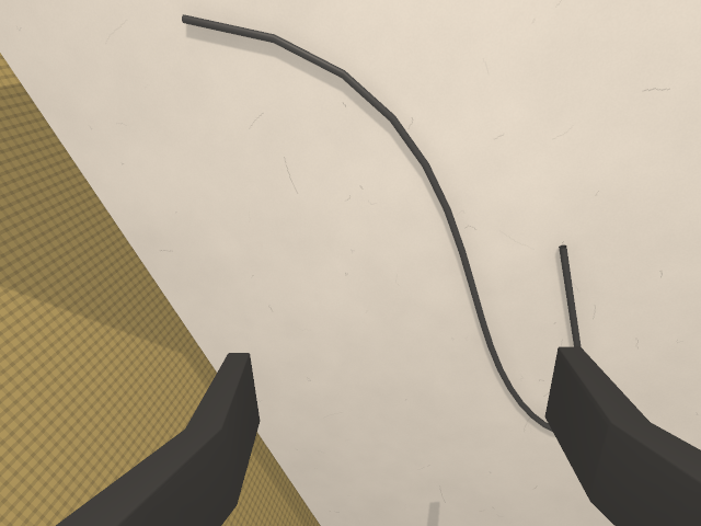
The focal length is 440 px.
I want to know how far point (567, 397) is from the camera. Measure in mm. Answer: Approximately 109 millimeters.
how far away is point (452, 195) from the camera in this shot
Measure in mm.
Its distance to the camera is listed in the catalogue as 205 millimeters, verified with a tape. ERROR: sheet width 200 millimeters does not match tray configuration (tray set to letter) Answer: 205 millimeters.
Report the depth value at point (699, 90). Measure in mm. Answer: Approximately 164 millimeters.
